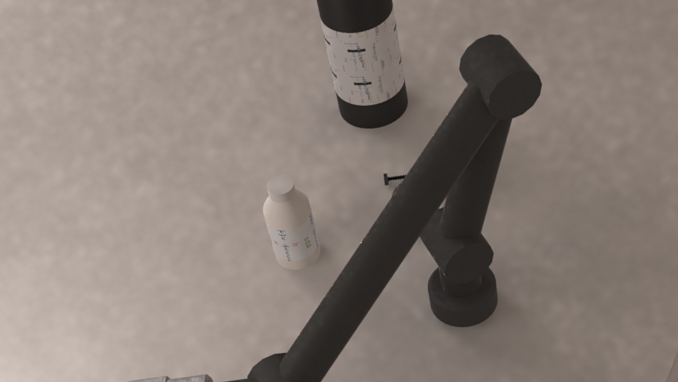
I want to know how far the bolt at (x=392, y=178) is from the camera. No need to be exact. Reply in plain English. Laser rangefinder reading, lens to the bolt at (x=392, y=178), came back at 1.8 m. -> Depth: 1.8 m.
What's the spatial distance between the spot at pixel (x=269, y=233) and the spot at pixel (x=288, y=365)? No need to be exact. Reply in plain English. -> I get 0.3 m.
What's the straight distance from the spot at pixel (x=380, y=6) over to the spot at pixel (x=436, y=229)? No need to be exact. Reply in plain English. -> Straight line: 0.3 m.
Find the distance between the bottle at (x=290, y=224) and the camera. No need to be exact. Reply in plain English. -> 1.7 m.
